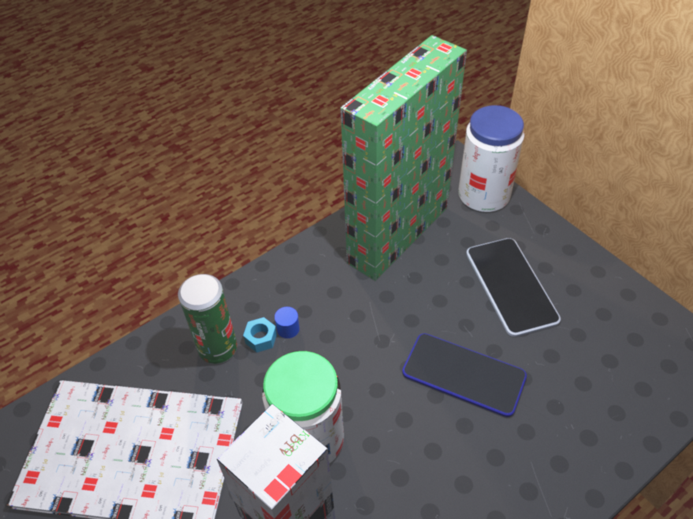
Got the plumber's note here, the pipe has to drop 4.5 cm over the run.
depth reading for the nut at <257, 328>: 96.2 cm
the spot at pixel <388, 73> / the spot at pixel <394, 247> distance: 26.2 cm
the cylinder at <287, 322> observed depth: 94.1 cm
